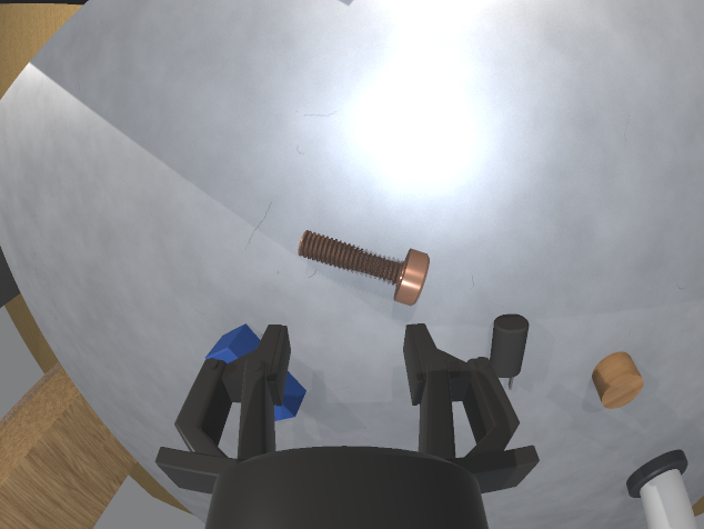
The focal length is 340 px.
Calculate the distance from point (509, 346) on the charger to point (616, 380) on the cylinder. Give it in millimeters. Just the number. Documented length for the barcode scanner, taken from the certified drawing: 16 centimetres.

94

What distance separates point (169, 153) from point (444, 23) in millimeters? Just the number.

186

